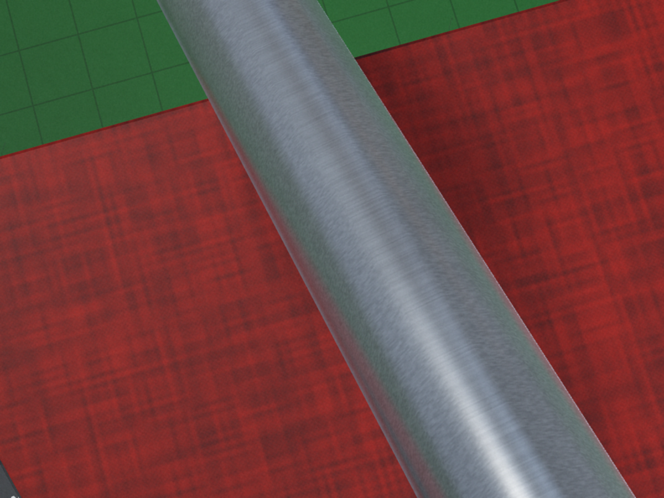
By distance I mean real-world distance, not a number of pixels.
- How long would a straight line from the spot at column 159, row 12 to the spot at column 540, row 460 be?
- Roughly 1155 mm
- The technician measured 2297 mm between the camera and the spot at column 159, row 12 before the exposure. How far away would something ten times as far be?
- 22970 mm
